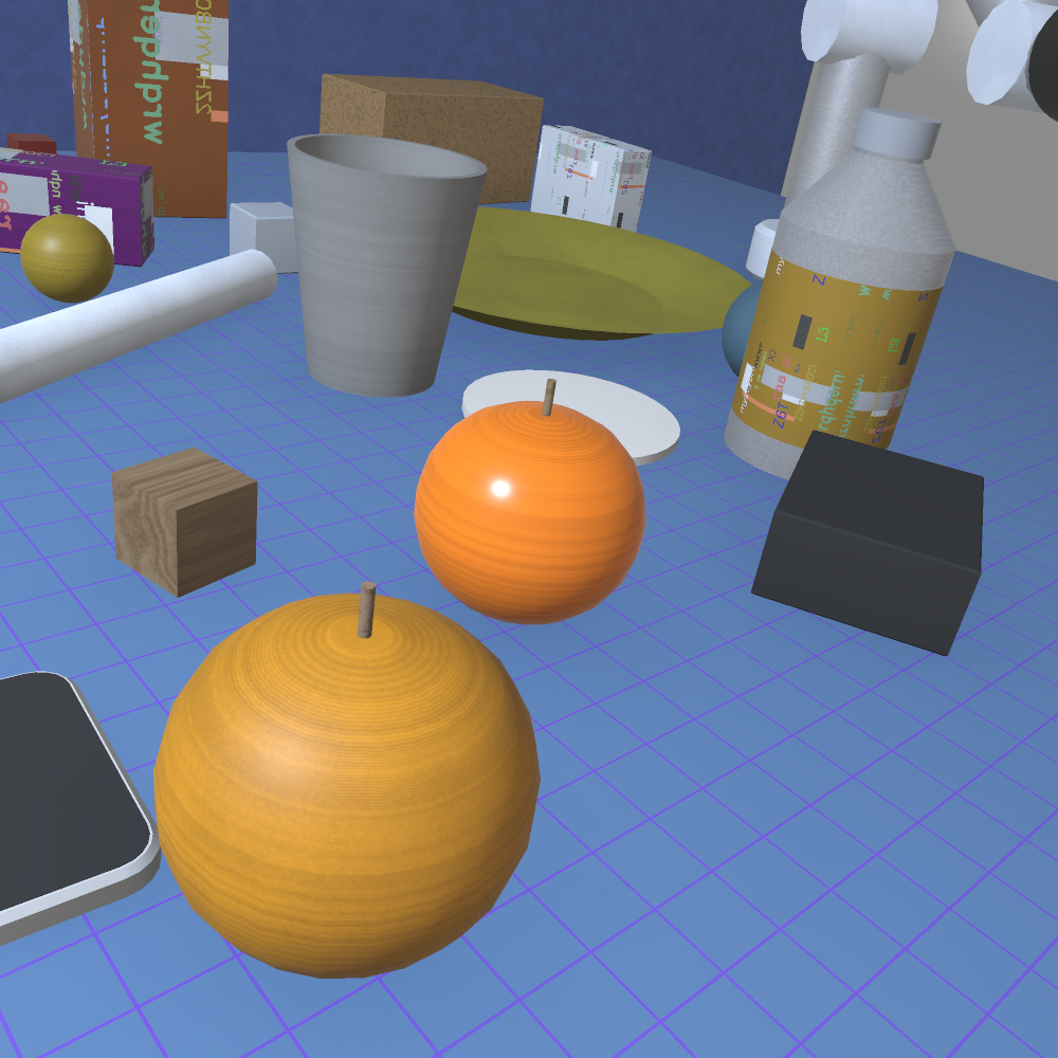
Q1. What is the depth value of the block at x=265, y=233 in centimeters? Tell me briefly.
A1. Roughly 56.1 cm from the viewpoint.

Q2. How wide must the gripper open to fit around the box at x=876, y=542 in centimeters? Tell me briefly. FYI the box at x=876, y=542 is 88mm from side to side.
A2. 8.8 cm

